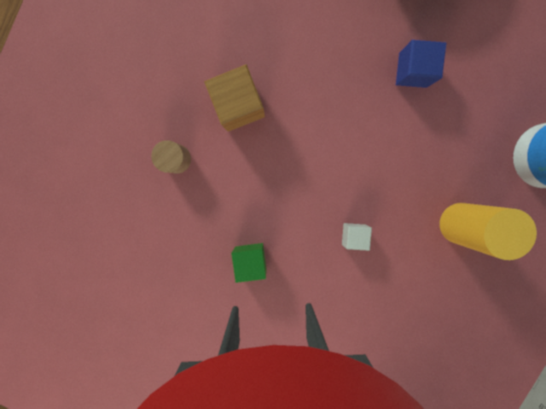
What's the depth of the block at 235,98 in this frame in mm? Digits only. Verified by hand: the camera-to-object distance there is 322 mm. 322
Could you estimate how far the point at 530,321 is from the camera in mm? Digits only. 389
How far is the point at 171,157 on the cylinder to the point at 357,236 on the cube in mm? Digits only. 236
